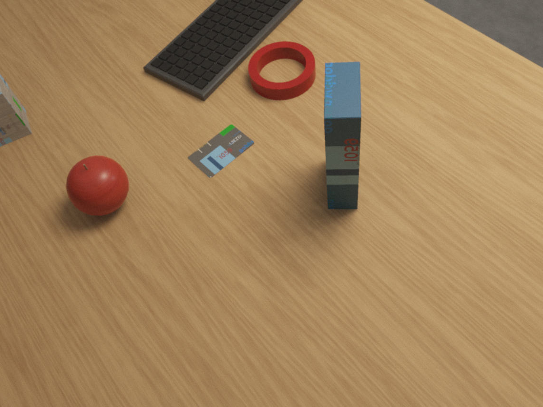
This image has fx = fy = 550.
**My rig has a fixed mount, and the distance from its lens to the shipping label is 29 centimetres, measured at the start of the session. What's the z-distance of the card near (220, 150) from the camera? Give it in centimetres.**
That's 79 centimetres.

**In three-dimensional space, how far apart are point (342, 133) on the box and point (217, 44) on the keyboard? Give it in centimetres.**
About 39.2 centimetres, straight-line.

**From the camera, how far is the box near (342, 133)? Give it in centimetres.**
Estimated at 58.6 centimetres.

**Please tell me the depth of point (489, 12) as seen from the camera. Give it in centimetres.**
Estimated at 212.7 centimetres.

